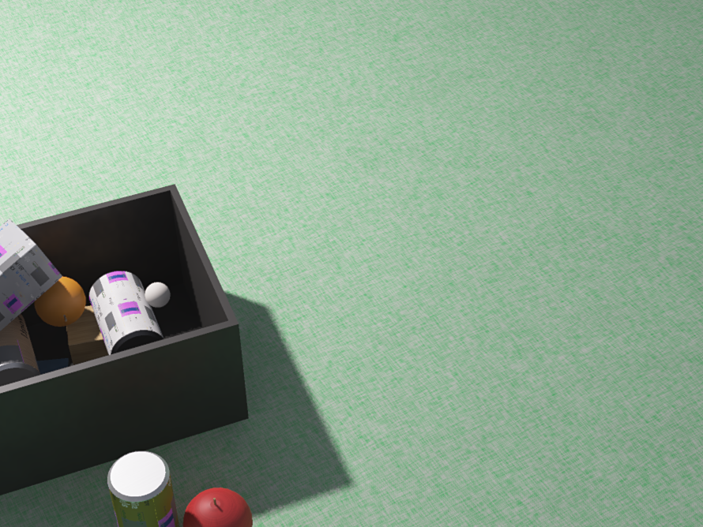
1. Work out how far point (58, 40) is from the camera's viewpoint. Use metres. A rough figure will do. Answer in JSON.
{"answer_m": 2.2}
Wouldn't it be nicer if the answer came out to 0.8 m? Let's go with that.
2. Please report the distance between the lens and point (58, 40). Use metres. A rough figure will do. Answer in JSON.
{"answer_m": 2.2}
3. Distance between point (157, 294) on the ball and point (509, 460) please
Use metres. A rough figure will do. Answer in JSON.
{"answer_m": 0.5}
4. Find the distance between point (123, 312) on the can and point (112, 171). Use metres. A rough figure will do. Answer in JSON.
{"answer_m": 0.4}
